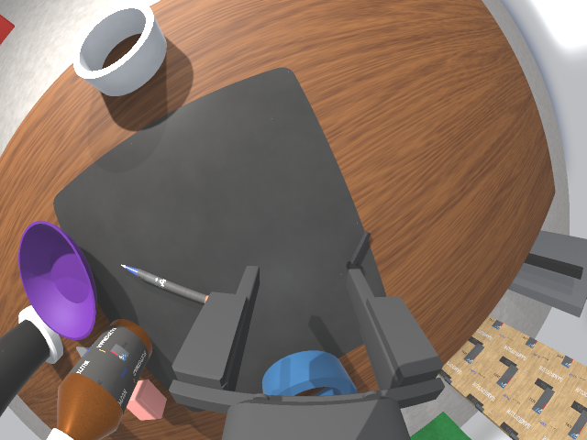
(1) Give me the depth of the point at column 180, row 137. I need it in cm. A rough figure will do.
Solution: Roughly 19 cm
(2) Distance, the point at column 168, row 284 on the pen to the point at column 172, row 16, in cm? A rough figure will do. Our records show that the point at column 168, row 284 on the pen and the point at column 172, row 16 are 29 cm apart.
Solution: 29 cm
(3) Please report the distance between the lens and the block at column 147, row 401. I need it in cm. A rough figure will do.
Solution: Roughly 17 cm
